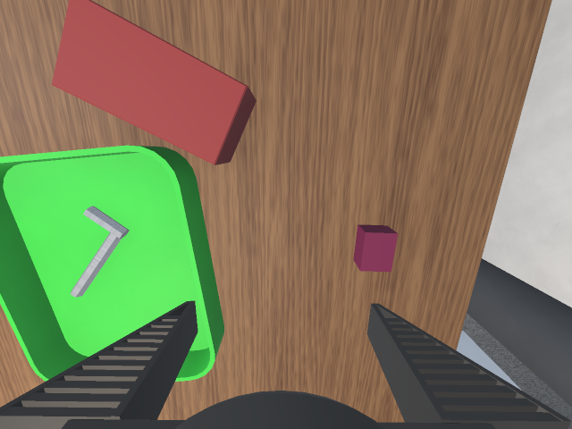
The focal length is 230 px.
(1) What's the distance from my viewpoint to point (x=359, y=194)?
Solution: 0.178 m
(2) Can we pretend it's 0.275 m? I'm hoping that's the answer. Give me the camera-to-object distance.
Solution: 0.178 m
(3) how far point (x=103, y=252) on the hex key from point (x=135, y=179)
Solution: 0.064 m
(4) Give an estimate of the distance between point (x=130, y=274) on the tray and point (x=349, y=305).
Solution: 0.191 m
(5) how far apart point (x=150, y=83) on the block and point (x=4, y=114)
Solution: 0.133 m
